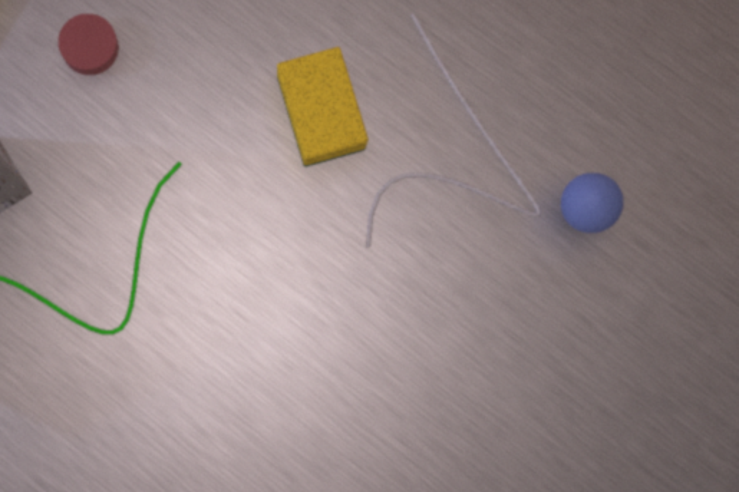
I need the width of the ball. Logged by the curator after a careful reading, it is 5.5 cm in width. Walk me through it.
Actual size: about 5.5 cm, as given
There's nothing to calculate: the width is 5.5 cm.
